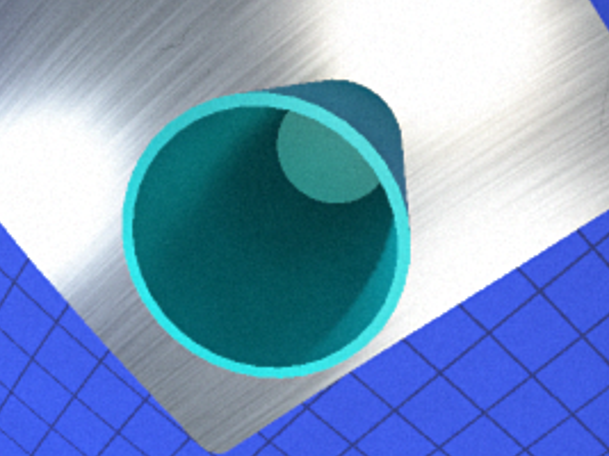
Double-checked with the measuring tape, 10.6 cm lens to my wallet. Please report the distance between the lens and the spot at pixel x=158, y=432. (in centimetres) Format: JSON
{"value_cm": 33.9}
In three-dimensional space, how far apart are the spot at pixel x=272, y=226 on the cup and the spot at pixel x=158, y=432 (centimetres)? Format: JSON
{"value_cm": 14.8}
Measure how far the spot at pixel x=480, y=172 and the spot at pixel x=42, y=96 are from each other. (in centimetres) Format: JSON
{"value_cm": 18.5}
